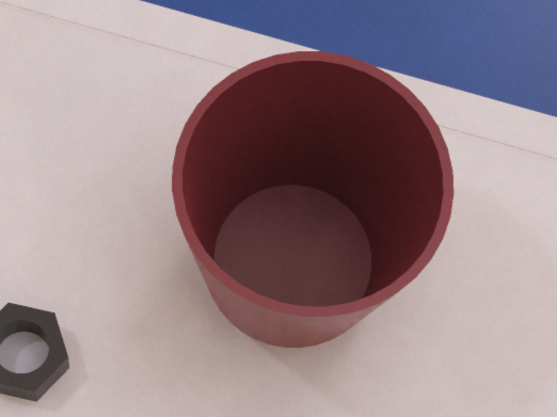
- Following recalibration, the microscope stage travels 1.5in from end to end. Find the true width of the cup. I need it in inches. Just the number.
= 3.1
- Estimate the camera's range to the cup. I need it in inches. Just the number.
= 26.2
